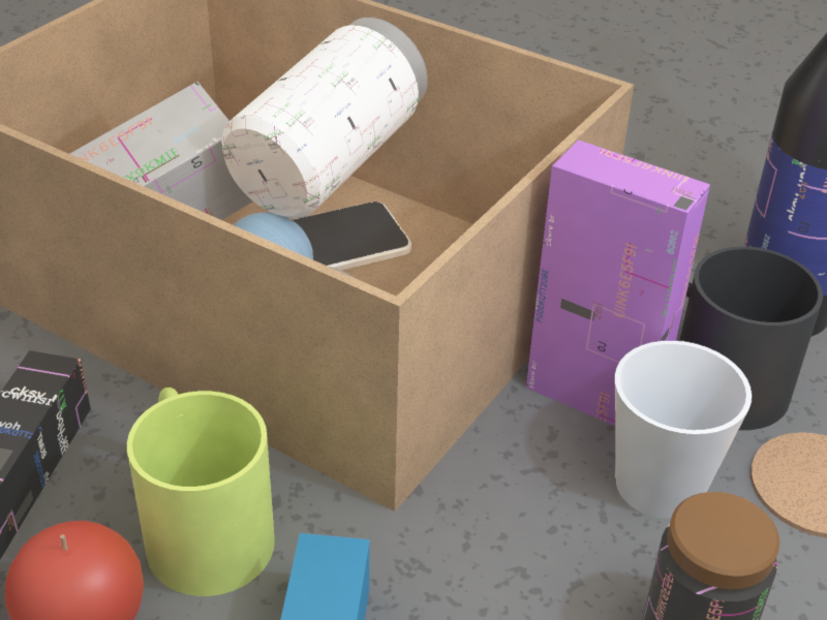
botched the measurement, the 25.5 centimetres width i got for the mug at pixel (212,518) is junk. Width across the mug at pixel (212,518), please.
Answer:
About 7.5 centimetres
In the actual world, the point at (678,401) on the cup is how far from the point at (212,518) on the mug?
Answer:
About 31.1 centimetres
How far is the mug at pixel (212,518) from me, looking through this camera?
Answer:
About 67.3 centimetres
